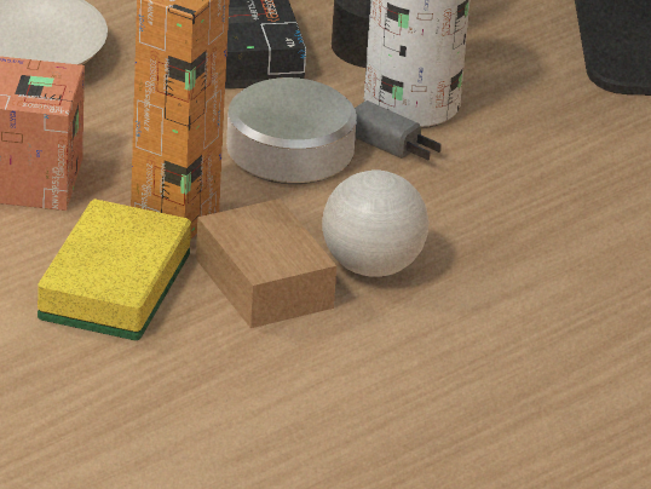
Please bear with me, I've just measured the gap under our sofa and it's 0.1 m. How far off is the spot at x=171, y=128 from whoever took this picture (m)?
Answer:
about 2.2 m
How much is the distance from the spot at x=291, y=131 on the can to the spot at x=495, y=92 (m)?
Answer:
about 0.2 m
